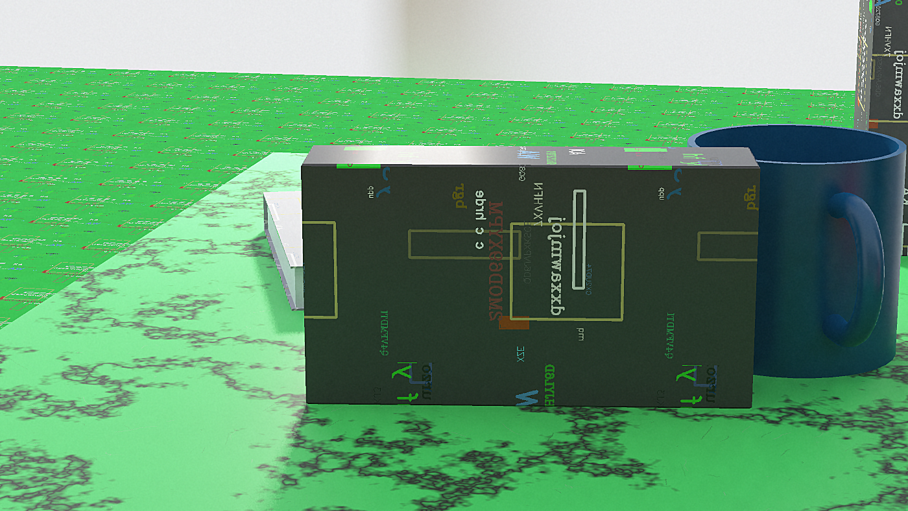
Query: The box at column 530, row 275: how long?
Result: 6.8 in
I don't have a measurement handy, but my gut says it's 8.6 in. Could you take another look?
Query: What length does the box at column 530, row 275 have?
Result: 6.8 in
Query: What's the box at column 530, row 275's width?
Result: 4 in
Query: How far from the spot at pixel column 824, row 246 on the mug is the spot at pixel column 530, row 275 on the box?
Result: 4.9 in
